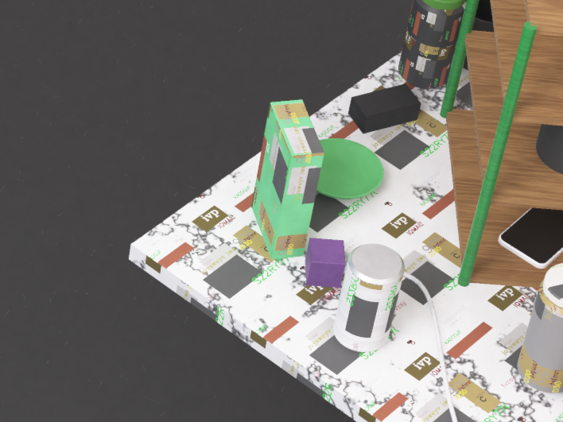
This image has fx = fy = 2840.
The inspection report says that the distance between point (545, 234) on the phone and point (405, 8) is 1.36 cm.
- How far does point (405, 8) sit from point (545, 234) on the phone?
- About 1.36 m, going by the photo. Is 1.36 cm a typo?
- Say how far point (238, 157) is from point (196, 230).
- approx. 1.04 m
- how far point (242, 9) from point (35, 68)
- approx. 0.39 m
